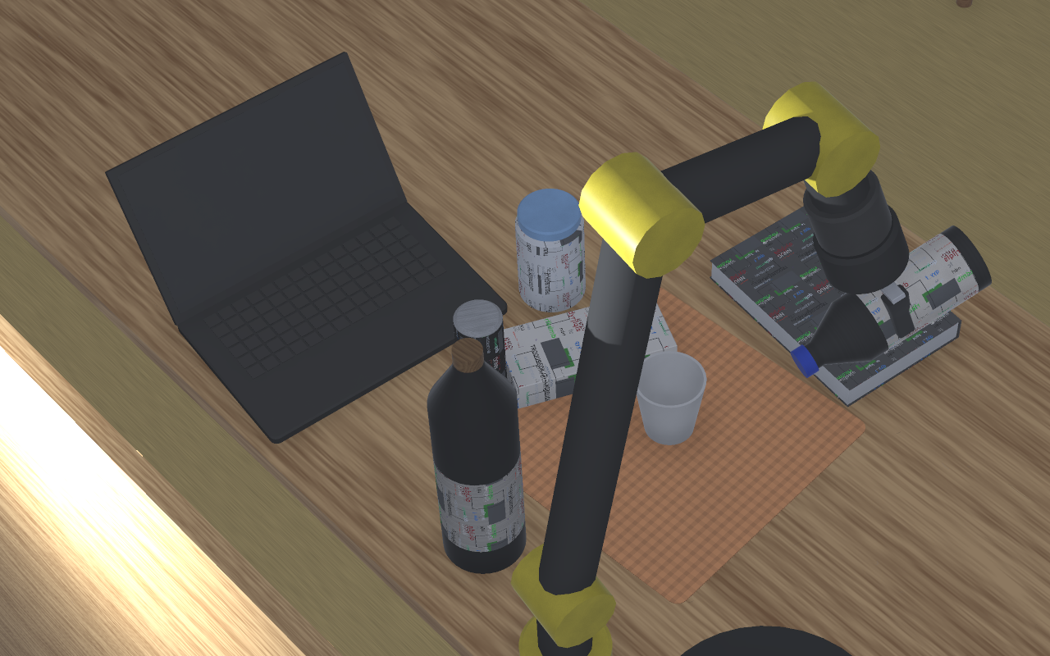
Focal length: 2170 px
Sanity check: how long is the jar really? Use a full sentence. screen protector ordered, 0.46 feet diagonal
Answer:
Along its longest axis, the jar measures 0.5 feet.
